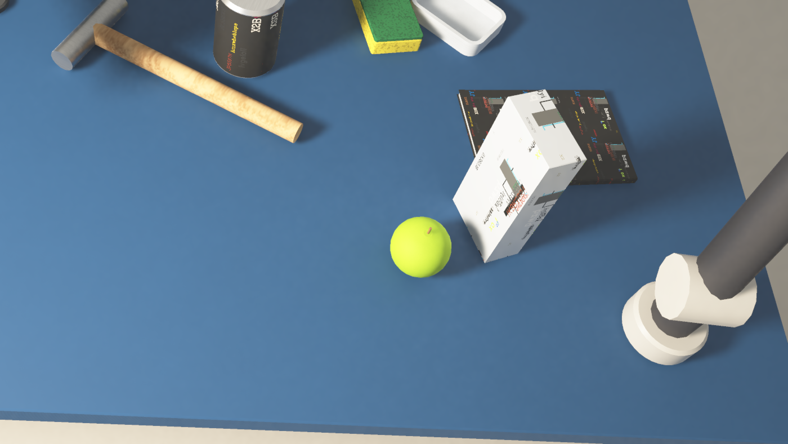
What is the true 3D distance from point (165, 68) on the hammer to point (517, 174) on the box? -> about 414 millimeters
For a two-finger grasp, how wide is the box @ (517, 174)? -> about 97 millimeters
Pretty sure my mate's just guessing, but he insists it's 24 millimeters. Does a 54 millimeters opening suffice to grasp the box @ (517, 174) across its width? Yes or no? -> no
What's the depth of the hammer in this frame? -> about 931 millimeters
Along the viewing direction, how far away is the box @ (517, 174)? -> about 818 millimeters
